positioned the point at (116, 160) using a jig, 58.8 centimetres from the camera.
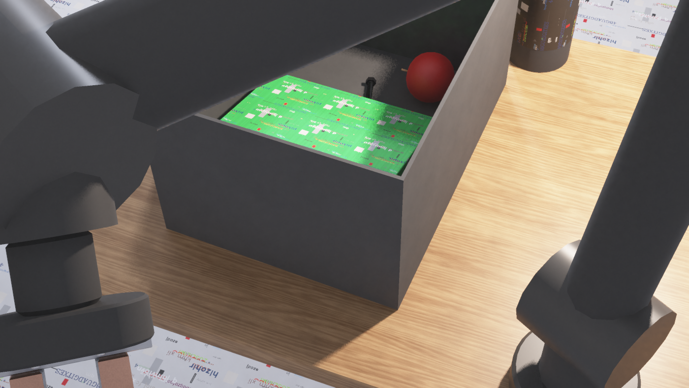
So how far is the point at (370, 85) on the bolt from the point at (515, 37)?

Around 23.5 centimetres.

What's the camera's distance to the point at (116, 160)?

58.8 centimetres.

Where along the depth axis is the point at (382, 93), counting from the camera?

Around 146.1 centimetres.

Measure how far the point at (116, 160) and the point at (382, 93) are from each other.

Around 90.5 centimetres.

